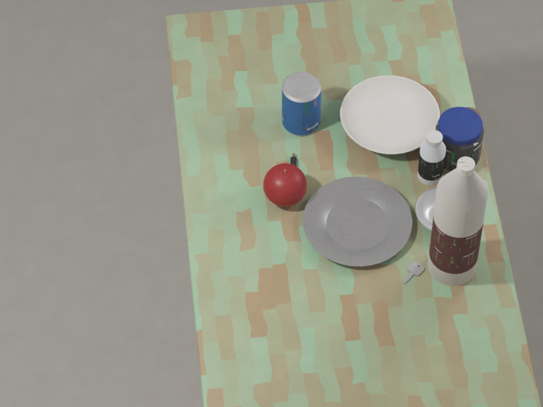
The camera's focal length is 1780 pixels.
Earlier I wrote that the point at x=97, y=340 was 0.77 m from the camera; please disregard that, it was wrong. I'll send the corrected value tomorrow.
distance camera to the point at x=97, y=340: 4.1 m
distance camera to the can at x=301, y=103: 3.32 m
